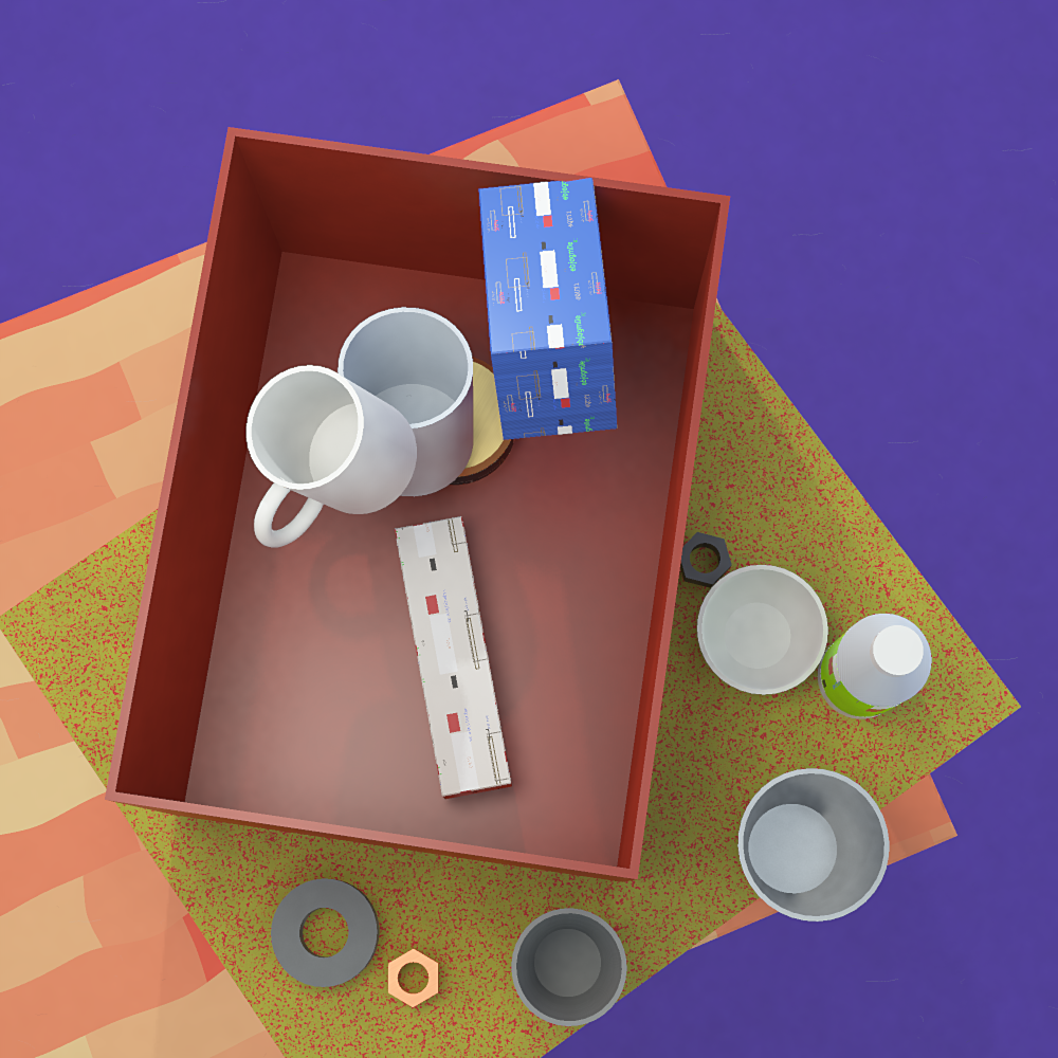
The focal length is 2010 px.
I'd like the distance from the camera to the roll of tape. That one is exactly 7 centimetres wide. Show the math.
True span = 7.0 cm (as stated)
Opposite edges: (286, 971), (363, 894)
Apparent span = √((363 - 286)² + (971 - 894)²) = 109 px
Distance = focal length × true span / apparent span = 2010 × 7.0 / 109 = 129.1 cm
